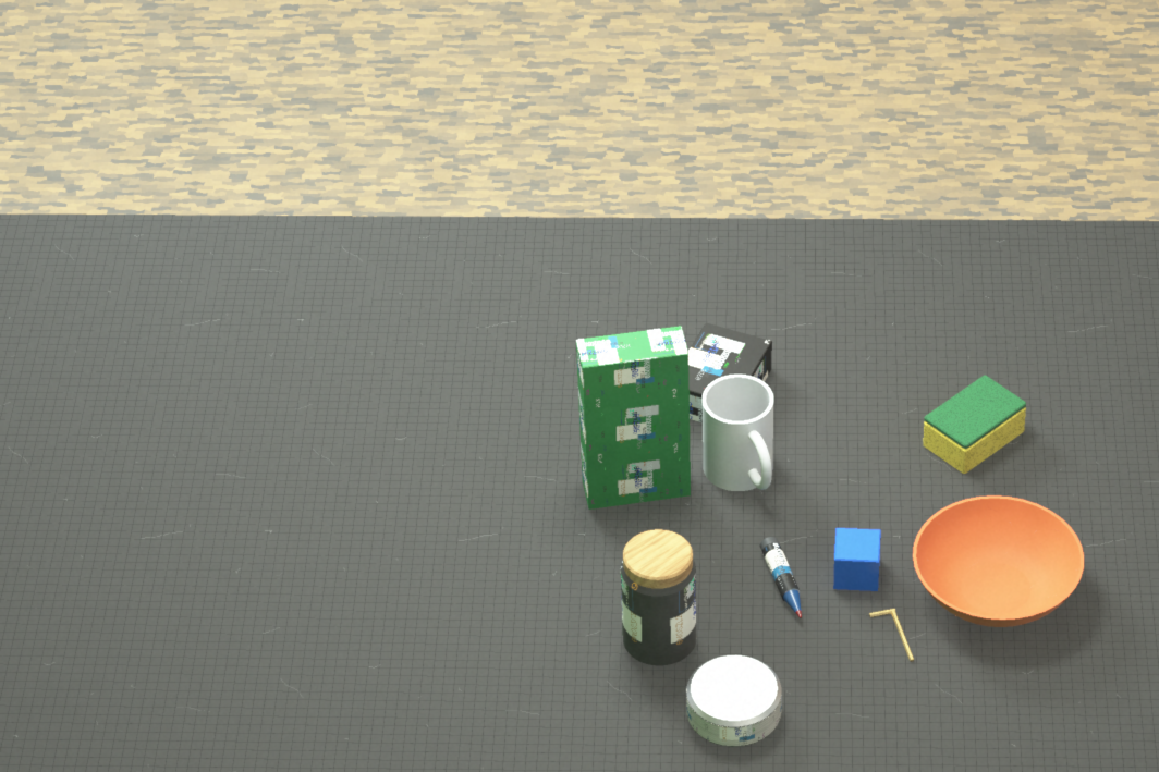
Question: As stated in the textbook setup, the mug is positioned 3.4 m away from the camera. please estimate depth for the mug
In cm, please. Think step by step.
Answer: Distance from the camera ≈ 340.0 cm, as given
No estimate is needed, so the answer is 340.0 cm.
